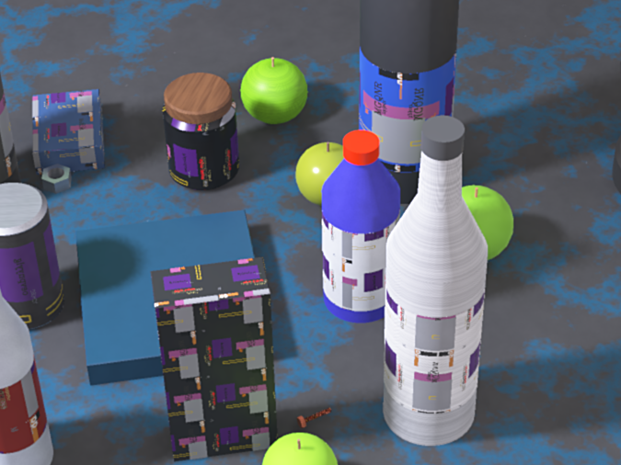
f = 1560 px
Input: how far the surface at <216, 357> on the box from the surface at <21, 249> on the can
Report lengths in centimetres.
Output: 22.4 cm
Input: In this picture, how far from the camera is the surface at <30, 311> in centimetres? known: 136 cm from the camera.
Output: 136 cm
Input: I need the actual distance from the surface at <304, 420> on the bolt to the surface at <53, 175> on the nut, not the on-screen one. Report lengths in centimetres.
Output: 40.2 cm
